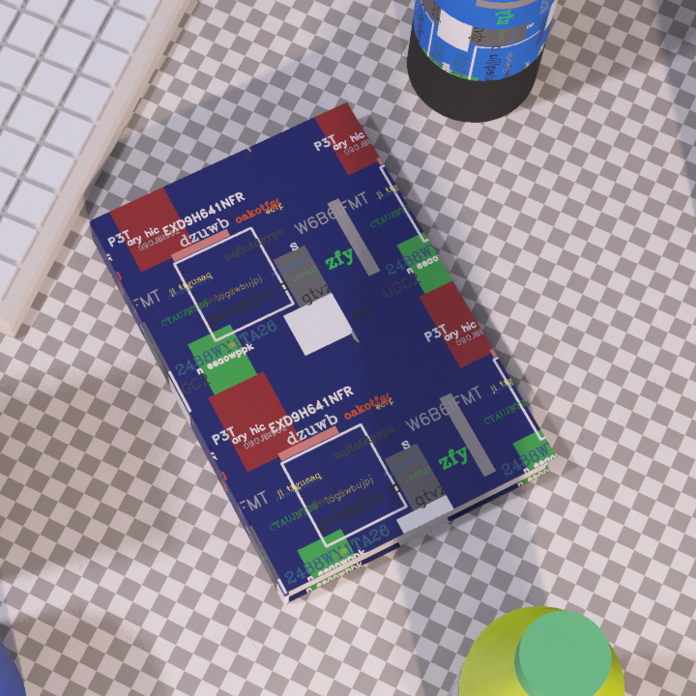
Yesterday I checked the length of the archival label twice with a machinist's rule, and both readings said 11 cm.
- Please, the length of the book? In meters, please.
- approx. 0.187 m
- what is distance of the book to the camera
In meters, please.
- approx. 0.831 m
